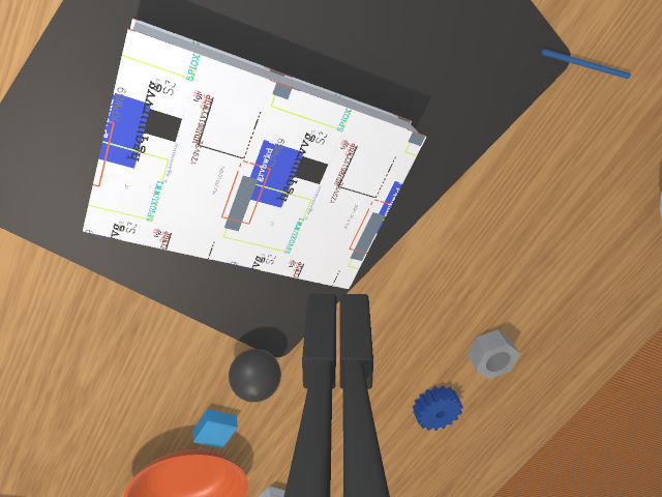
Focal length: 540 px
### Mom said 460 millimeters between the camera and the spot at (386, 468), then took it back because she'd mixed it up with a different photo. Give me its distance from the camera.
About 595 millimeters.

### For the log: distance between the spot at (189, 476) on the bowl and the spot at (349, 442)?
About 474 millimeters.

